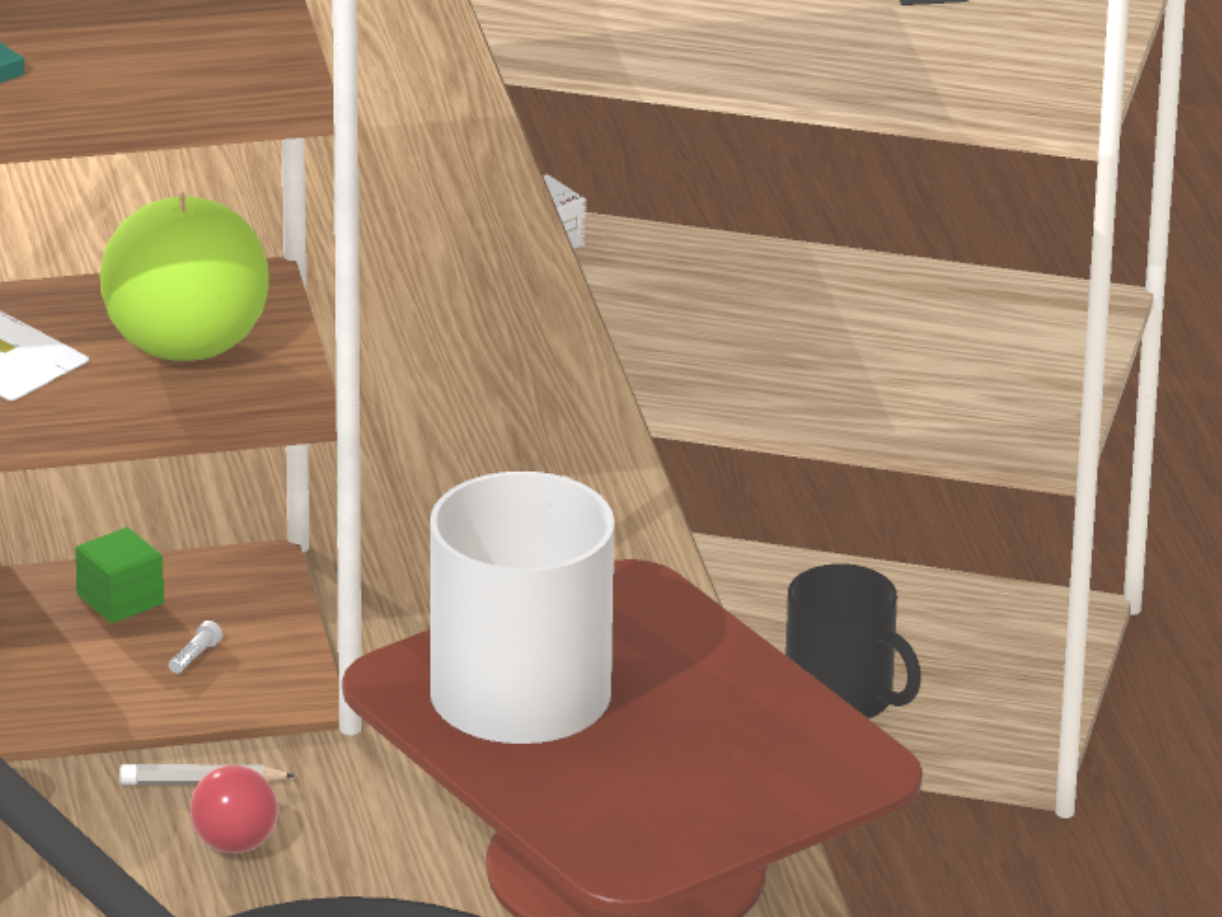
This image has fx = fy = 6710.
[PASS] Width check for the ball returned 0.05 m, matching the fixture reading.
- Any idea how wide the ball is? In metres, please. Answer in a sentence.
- You said it's 0.05 m.
